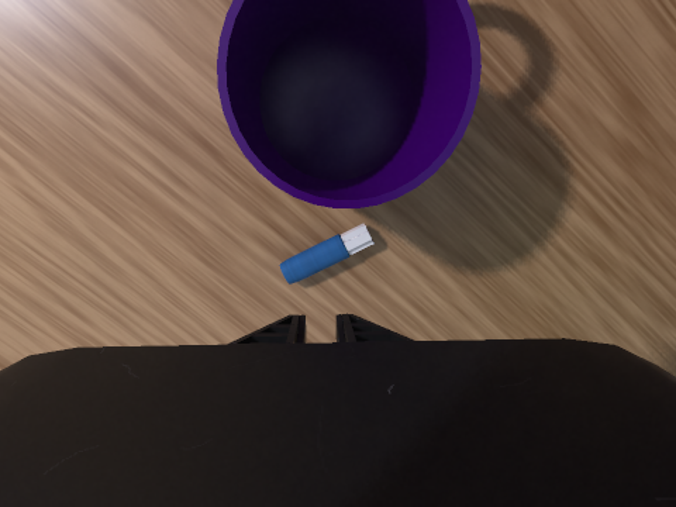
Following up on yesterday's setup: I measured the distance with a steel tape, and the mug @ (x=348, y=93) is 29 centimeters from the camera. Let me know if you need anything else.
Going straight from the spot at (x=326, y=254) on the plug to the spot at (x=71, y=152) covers 20.5 centimeters.
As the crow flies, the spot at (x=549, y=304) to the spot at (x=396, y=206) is 15.6 centimeters.
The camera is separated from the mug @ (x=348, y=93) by 29 centimeters.
